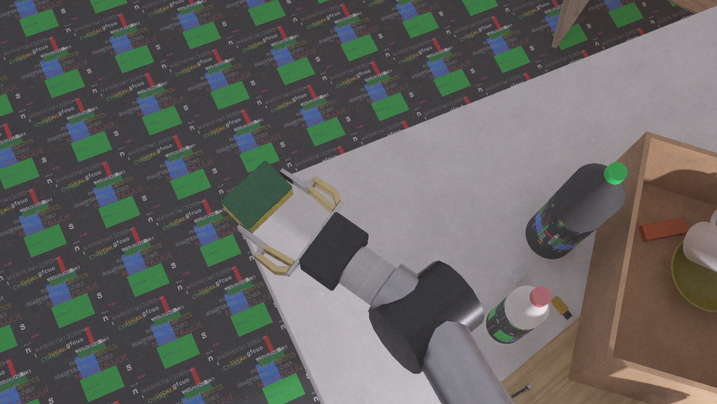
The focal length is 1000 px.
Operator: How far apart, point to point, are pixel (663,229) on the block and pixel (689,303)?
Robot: about 0.14 m
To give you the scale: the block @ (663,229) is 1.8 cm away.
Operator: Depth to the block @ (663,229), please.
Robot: 1.8 cm can't be right. It looks like about 1.79 m.
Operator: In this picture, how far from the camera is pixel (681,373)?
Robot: about 1.72 m
